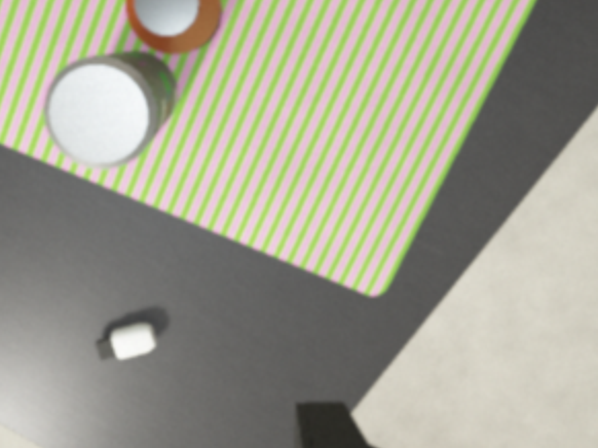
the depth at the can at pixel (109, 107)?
30.2 cm
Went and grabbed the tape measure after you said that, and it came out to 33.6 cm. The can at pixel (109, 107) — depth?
33.6 cm
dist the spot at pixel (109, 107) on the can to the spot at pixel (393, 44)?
23.5 cm
